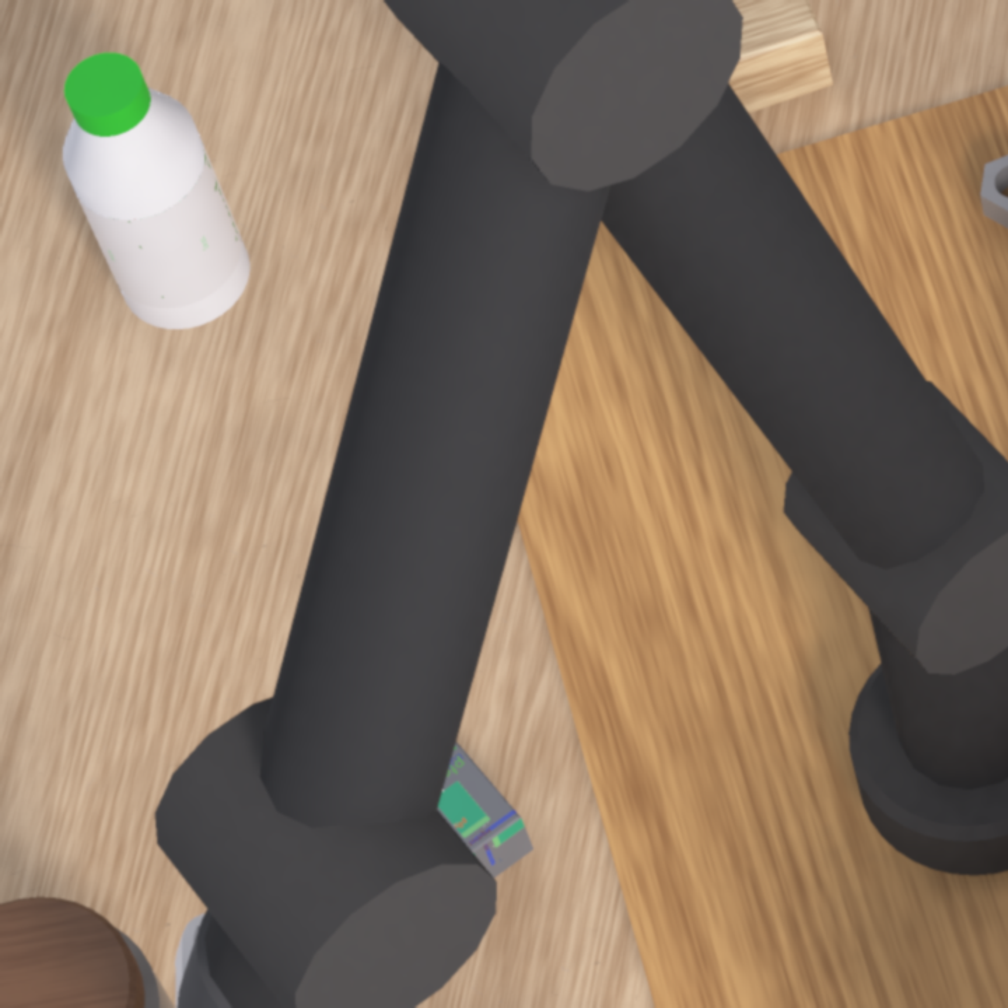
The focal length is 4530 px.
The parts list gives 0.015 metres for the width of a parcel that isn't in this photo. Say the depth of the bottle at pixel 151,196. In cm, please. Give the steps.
Real size ≈ 5.1 cm
Edges: (87, 215), (210, 163)
Size in the image = √((210 - 87)² + (215 - 163)²) = 134 px
Depth = focal length · real size / size in the image = 4530 · 5.1 / 134 = 172.4 cm
